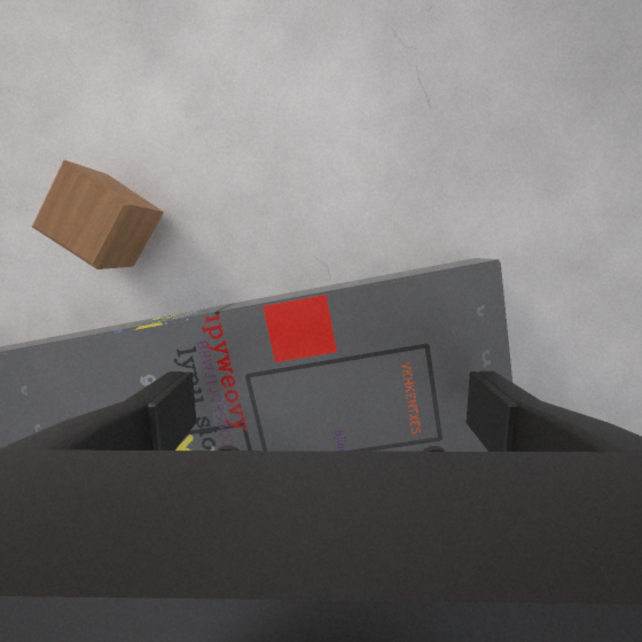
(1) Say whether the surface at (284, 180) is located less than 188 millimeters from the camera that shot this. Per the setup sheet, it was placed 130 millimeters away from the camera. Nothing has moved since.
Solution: yep
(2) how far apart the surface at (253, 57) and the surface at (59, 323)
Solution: 123 millimeters
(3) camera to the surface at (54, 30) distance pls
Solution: 124 millimeters
